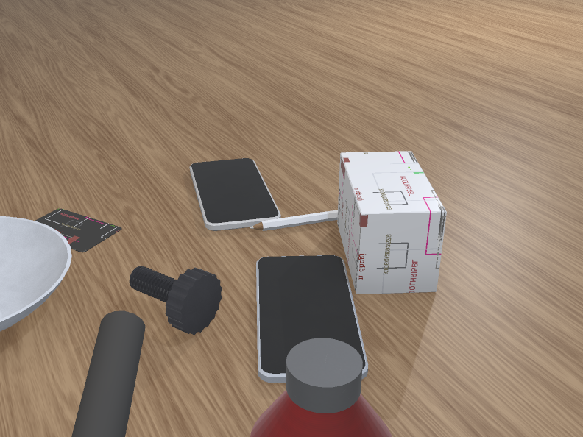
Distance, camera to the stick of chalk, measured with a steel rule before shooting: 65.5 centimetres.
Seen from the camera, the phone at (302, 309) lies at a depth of 53.4 centimetres.
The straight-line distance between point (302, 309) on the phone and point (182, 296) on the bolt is 9.7 centimetres.
